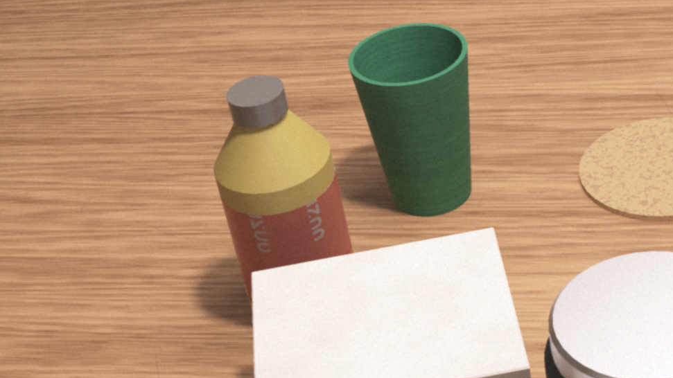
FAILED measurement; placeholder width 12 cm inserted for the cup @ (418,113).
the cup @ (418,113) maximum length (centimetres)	11.4
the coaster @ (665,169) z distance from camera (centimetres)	88.2
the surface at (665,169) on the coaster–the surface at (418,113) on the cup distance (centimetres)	15.8
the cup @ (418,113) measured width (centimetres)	6
